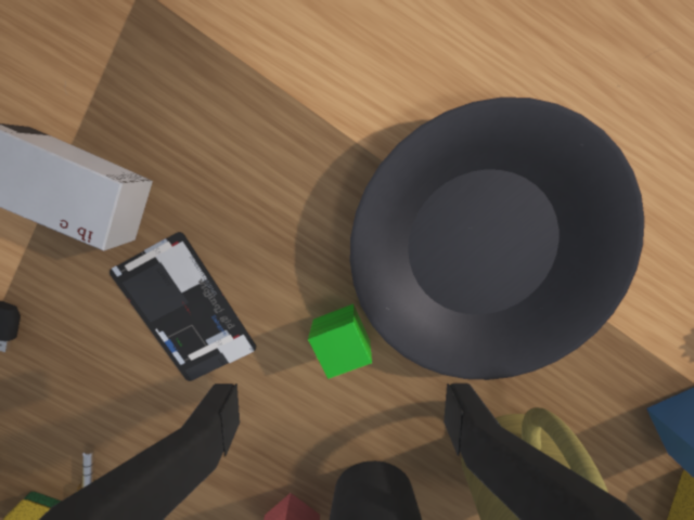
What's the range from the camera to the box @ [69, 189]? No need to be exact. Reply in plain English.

That's 17cm.

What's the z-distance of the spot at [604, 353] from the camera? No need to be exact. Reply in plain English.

Its depth is about 22cm.

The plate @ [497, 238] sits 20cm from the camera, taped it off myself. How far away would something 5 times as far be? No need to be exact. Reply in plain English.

Going by the figure you gave, it's 100cm.

